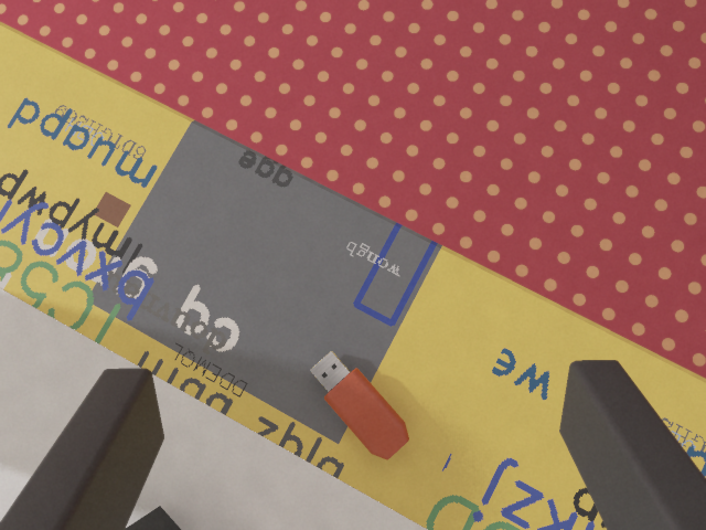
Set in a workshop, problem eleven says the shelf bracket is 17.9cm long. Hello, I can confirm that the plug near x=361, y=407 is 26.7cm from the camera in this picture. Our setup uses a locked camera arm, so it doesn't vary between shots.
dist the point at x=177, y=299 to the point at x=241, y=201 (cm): 5.9
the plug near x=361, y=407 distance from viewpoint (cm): 26.7
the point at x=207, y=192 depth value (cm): 29.8
